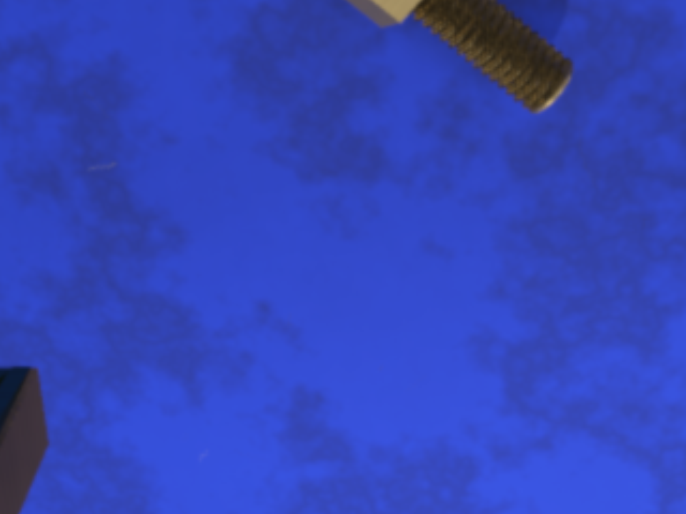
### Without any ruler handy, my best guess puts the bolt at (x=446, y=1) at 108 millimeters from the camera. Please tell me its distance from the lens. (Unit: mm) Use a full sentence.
The camera sees the bolt at (x=446, y=1) at a depth of 225 millimeters.

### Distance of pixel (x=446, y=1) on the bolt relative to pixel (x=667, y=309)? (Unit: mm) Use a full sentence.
In the real scene, pixel (x=446, y=1) on the bolt and pixel (x=667, y=309) are separated by 84 millimeters, point to point.

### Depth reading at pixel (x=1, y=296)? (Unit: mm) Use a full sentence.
The range from the camera to pixel (x=1, y=296) is 275 millimeters.

